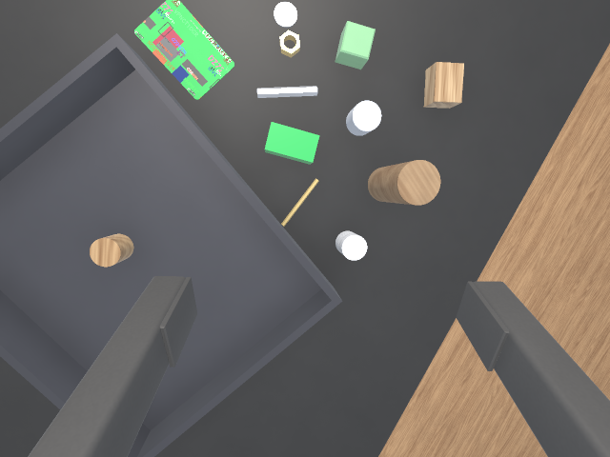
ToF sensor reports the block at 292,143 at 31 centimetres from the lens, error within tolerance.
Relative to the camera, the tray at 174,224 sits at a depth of 32.8 centimetres.
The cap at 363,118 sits 31.2 centimetres from the camera.
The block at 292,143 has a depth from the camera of 31 centimetres.
